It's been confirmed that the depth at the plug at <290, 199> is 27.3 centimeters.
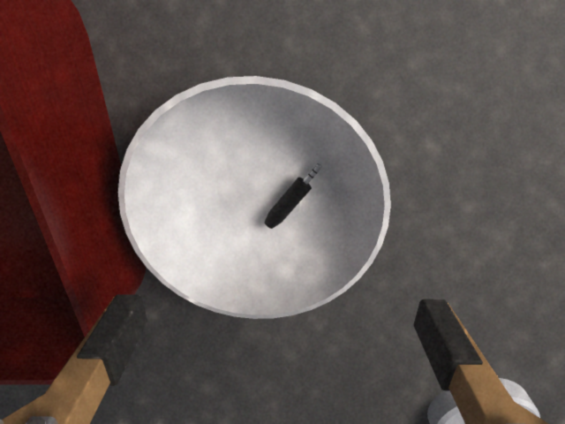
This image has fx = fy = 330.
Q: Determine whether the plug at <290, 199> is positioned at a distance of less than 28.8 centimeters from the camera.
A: Yes.
